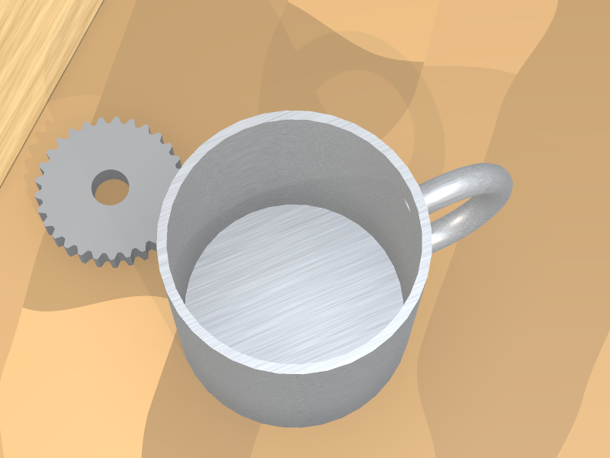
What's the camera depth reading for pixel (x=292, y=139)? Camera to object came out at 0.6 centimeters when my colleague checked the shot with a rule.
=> 0.6 centimeters can't be right. It looks like about 51.1 centimeters.
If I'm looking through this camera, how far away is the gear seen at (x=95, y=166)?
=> Roughly 57.1 centimeters.
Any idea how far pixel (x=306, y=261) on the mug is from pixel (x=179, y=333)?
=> Roughly 6.7 centimeters.
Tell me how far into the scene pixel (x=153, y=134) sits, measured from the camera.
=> Roughly 57.5 centimeters.
